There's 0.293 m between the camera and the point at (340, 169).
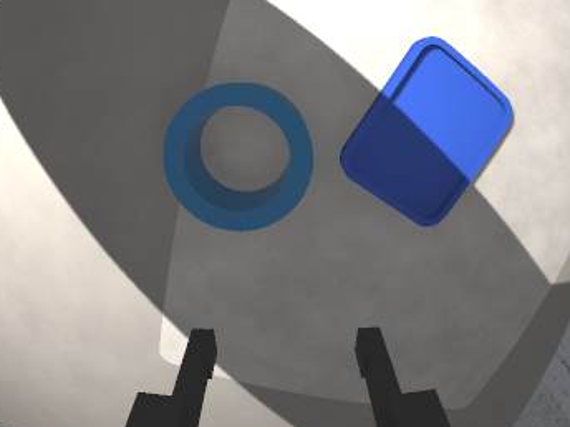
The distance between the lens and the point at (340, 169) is 0.293 m.
